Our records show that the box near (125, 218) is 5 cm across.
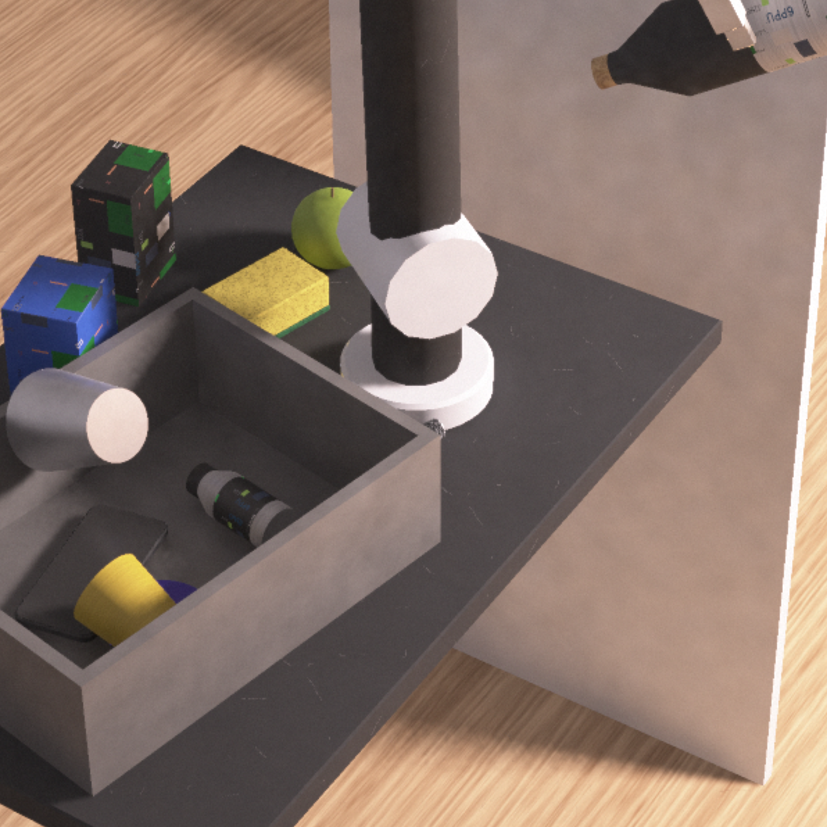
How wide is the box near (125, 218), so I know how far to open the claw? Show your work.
Physical size = 5.0 cm (as stated)
There's nothing to calculate: the width is 5.0 cm.
